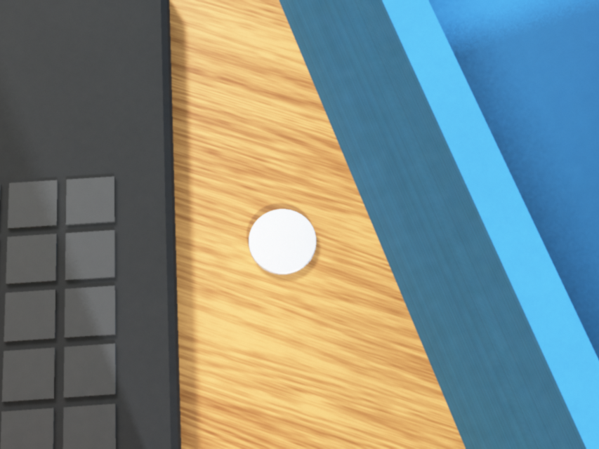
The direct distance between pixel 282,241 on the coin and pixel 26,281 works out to 0.085 m.
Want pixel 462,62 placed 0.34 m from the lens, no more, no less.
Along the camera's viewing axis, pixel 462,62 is 0.356 m out.
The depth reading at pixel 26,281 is 0.32 m.
